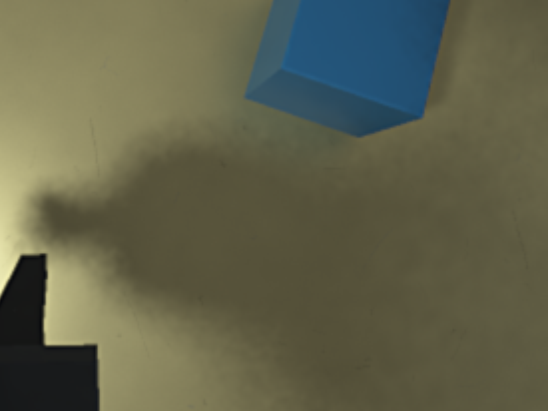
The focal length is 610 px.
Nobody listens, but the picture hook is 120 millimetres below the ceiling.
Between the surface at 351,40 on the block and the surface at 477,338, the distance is 146 millimetres.
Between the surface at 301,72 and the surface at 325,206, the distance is 77 millimetres.
